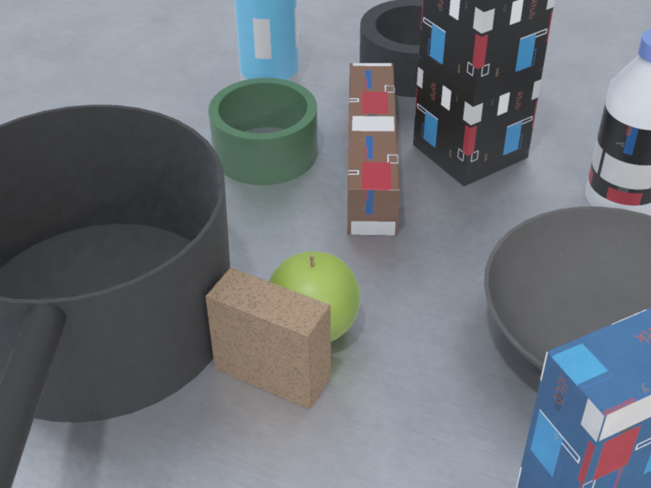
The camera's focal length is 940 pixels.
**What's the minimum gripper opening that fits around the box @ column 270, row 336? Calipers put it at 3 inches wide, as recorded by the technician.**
3 inches

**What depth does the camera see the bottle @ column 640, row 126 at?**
24 inches

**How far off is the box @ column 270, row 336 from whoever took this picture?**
21 inches

